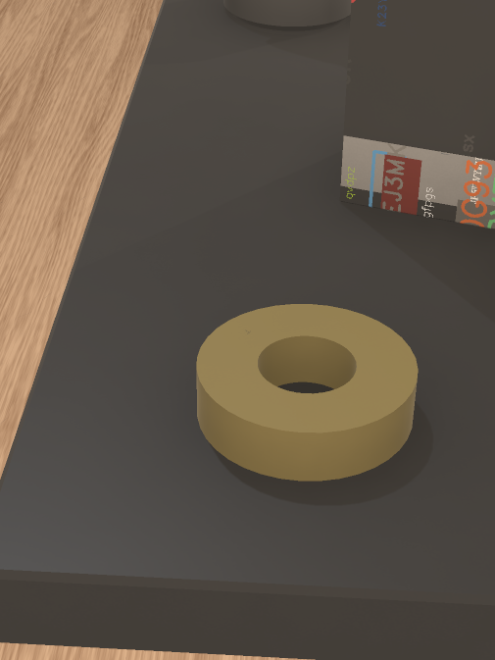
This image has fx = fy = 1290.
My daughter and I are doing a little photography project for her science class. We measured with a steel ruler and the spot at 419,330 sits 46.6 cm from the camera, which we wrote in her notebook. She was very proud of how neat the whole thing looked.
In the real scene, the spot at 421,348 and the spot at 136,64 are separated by 220.1 cm, point to point.
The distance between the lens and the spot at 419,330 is 46.6 cm.
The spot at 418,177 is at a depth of 52.7 cm.
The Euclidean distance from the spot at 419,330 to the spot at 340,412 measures 8.4 cm.
